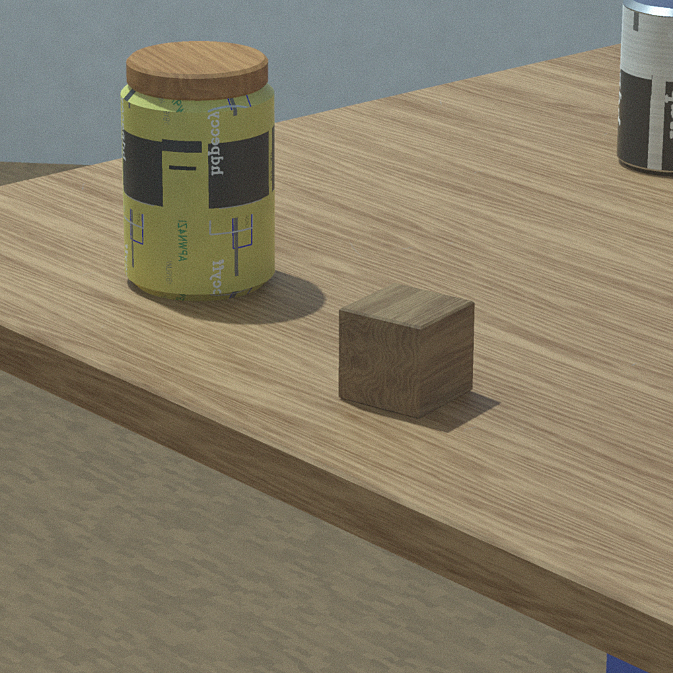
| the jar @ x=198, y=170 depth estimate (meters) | 1.5 |
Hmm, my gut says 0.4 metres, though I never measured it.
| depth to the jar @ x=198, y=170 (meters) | 1.5 |
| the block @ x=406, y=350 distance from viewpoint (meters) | 1.3 |
